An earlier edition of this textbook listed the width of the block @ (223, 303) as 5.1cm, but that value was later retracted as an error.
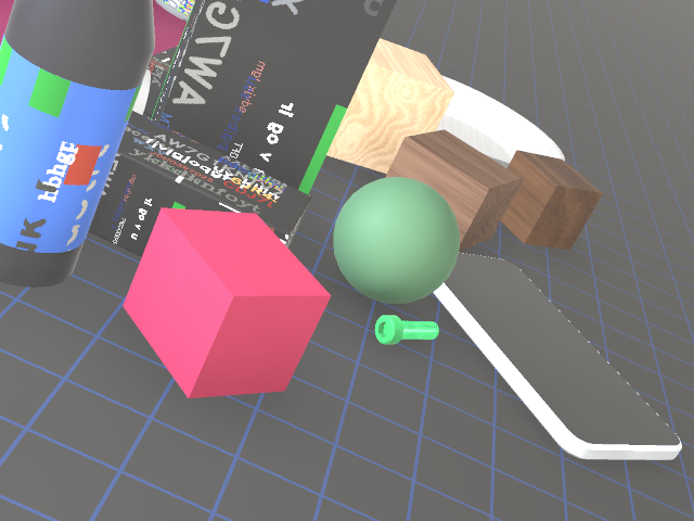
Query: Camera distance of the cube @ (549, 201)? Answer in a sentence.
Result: Relative to the camera, the cube @ (549, 201) sits at a depth of 63.2cm.
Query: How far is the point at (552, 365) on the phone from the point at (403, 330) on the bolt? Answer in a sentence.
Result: The direct distance between the point at (552, 365) on the phone and the point at (403, 330) on the bolt works out to 7.8cm.
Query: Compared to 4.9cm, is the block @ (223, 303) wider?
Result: Yes.
